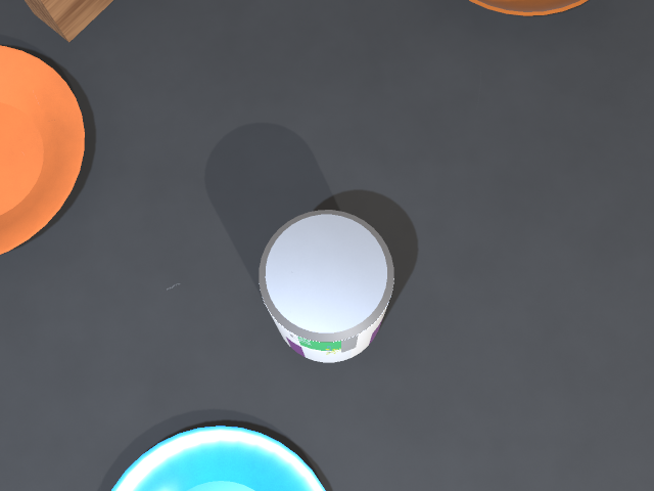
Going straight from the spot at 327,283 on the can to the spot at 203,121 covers 208 millimeters.
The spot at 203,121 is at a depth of 522 millimeters.
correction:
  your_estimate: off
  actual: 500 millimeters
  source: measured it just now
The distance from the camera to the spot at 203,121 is 500 millimeters.
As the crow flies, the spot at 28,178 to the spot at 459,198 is 300 millimeters.
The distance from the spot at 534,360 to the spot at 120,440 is 270 millimeters.
